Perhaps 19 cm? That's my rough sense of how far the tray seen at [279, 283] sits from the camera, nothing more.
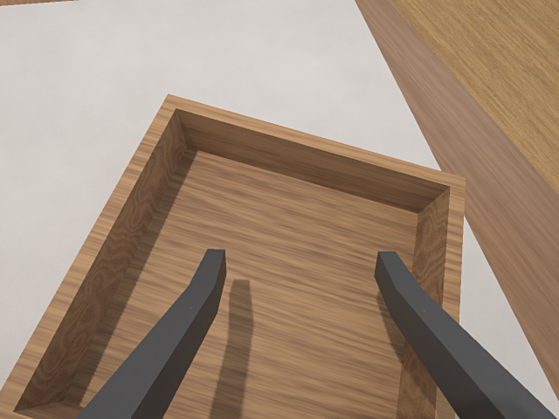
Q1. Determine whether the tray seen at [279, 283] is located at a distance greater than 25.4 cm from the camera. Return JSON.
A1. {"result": false}

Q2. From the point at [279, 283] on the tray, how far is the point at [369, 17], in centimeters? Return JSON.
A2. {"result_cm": 23.6}

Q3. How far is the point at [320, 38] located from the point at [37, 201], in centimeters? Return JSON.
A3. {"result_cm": 22.2}

